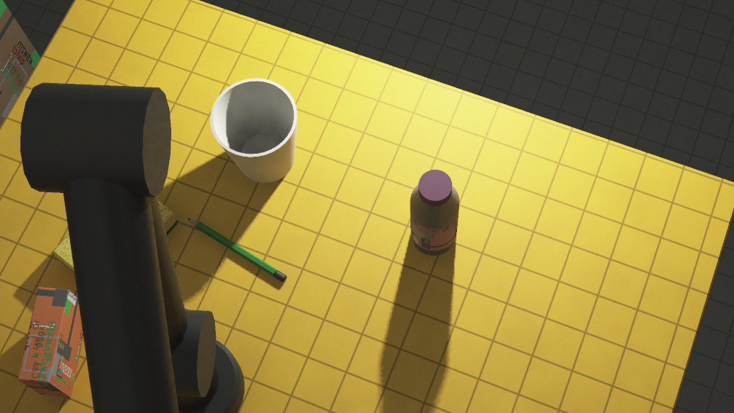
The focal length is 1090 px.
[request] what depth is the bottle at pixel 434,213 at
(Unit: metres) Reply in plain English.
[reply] The camera is separated from the bottle at pixel 434,213 by 0.975 m.
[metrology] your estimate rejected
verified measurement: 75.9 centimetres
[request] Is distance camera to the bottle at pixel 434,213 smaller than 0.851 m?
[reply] Yep.
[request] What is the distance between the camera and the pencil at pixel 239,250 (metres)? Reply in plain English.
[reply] The depth at the pencil at pixel 239,250 is 0.834 m.
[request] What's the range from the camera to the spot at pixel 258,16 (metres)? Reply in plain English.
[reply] The distance between the lens and the spot at pixel 258,16 is 1.522 m.
